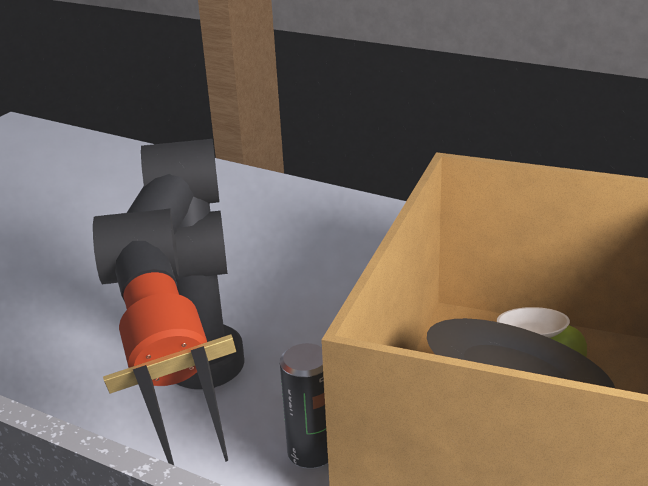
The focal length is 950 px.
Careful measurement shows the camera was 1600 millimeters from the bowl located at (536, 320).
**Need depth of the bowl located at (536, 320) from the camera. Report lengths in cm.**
160

